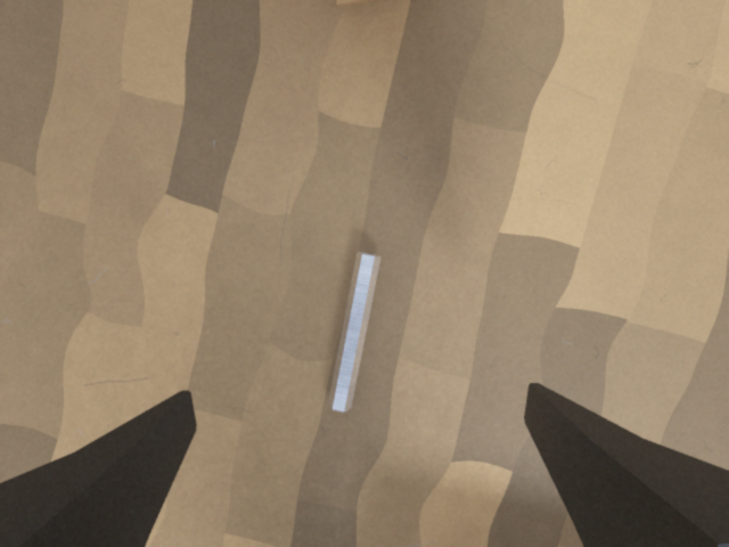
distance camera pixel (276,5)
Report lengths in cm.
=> 14.6 centimetres, roughly.
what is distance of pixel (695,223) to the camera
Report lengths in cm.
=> Looks like 14.2 centimetres.
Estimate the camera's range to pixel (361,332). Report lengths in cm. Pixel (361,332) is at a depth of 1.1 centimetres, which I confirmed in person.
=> About 14.5 centimetres, going by the photo. Is 1.1 centimetres a typo?
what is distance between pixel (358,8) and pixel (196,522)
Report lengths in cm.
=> My estimate is 22 centimetres.
